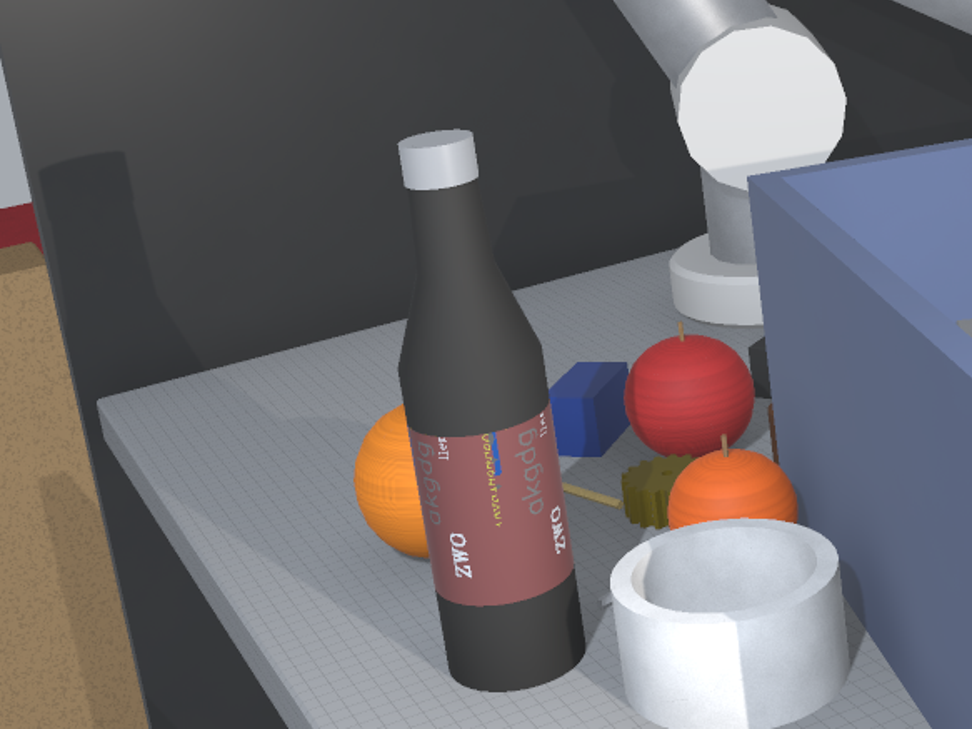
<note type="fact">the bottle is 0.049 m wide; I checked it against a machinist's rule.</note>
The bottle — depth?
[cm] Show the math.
Actual size = 4.9 cm, as given
Edges: (408, 422), (549, 399)
Apparent size = √((549 − 408)² + (422 − 399)²) = 143 px
Focal length ≈ 1830 px
Distance from the camera = focal length × actual size / apparent size = 1830 × 4.9 / 143 = 62.7 cm
